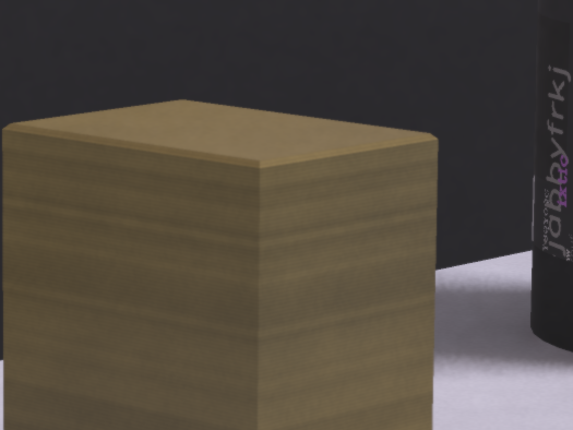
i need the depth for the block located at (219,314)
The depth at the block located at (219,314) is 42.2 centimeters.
42.2 centimeters

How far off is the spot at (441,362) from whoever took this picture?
52.9 centimeters

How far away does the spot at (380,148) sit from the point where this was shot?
43.1 centimeters

